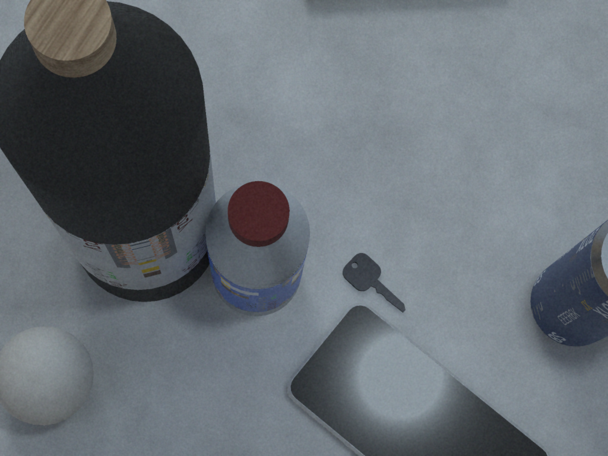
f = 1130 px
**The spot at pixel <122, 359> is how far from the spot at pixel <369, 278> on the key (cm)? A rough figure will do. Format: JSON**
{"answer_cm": 16}

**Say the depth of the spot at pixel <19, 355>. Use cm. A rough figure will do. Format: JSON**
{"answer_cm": 62}

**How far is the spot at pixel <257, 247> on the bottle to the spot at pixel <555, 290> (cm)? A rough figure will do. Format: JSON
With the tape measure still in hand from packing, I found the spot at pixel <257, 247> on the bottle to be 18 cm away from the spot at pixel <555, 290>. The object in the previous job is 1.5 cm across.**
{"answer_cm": 18}

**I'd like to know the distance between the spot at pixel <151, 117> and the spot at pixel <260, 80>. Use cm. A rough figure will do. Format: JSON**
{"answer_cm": 29}

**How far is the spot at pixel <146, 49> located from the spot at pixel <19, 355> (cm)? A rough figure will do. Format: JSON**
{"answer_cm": 25}

